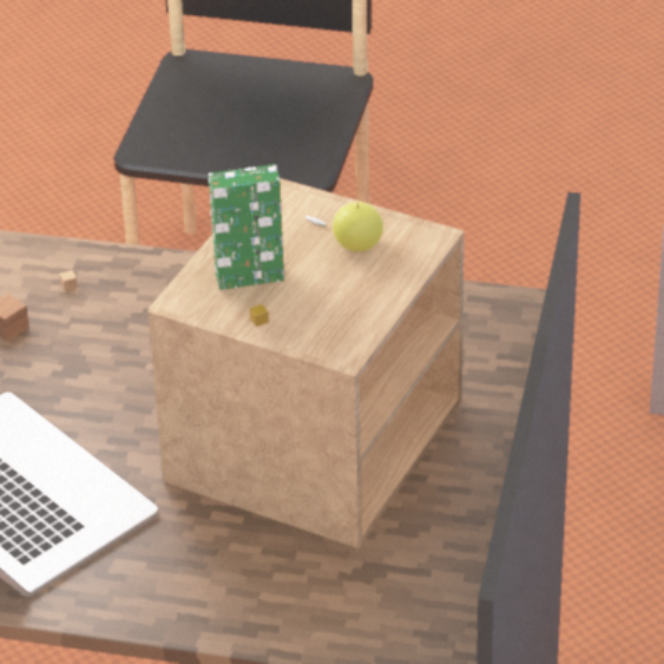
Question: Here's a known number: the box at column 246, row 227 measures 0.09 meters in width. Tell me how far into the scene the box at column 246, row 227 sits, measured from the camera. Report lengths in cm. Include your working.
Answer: Real span ≈ 9.0 cm (from the question)
Edges: (212, 229), (281, 225)
Span in pixels = √((281 - 212)² + (229 - 225)²) = 69 px
Focal length ≈ 2610 px
Distance = focal length · real span / span in pixels = 2610 · 9.0 / 69 = 340.4 cm
